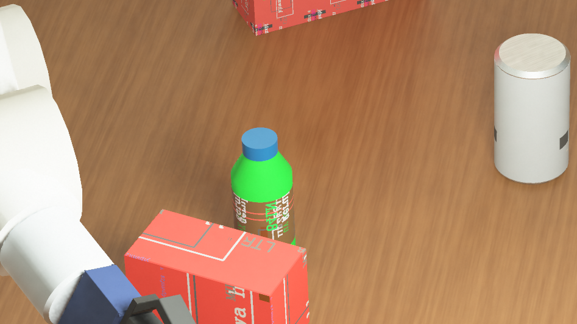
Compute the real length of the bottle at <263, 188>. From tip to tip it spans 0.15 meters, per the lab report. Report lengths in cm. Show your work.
True size: about 15.0 cm (as stated)
No estimate is needed, so the answer is 15.0 cm.
